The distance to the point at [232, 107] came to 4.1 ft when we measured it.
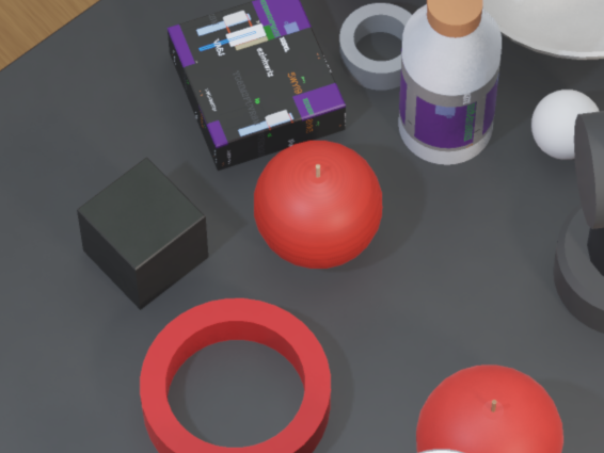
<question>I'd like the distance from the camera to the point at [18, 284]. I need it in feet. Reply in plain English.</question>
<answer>The depth is 4.1 ft.</answer>
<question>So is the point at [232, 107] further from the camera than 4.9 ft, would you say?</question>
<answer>No</answer>
